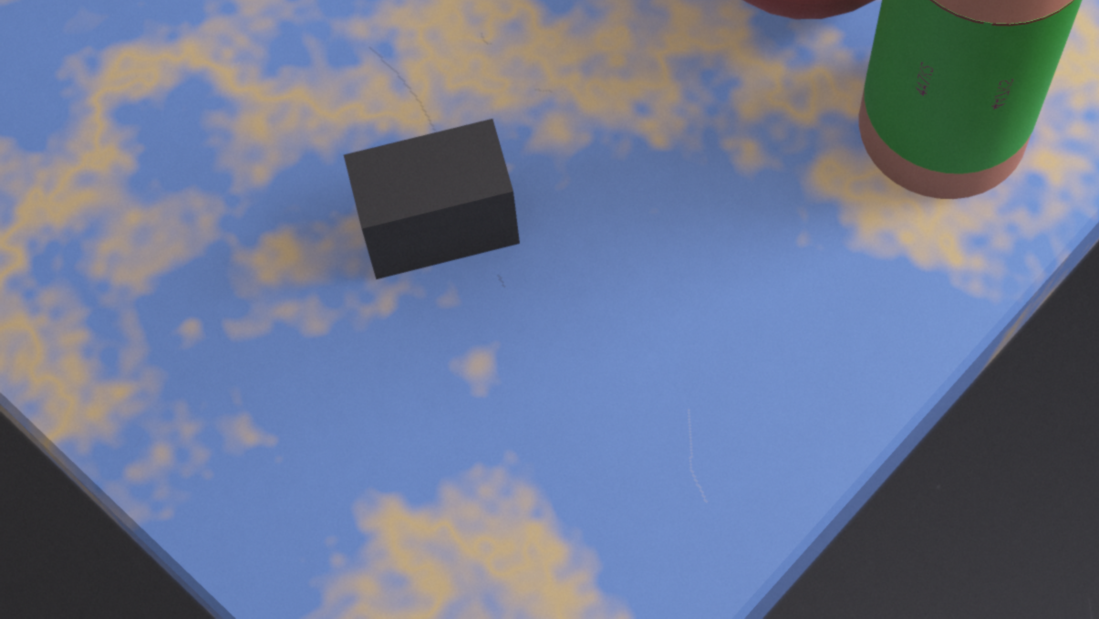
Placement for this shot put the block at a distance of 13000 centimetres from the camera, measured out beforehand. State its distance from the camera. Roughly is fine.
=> Roughly 50 centimetres. The 13000 centimetres figure must have the wrong number or unit.
